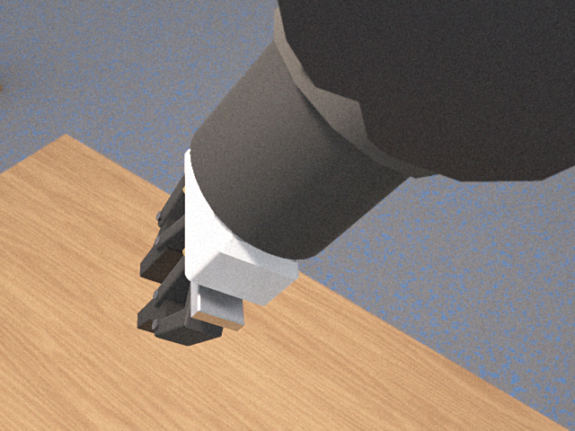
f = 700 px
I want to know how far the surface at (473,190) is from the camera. About 200.7 centimeters
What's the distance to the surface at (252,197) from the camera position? About 24.3 centimeters
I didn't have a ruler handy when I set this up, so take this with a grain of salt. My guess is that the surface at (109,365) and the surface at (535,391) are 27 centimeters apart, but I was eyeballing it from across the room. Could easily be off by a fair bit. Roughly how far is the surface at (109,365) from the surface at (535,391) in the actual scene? About 115.9 centimeters
